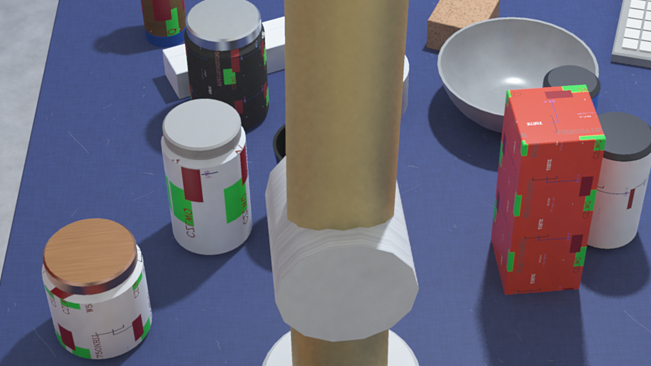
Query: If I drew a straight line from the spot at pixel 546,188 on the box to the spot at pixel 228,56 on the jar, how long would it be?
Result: 362 millimeters
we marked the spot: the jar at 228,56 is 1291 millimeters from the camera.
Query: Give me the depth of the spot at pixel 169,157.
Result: 1165 millimeters
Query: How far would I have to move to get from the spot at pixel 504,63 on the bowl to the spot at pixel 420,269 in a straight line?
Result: 306 millimeters
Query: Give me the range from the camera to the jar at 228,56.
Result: 1291 millimeters
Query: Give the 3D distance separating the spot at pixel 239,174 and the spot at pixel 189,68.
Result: 188 millimeters
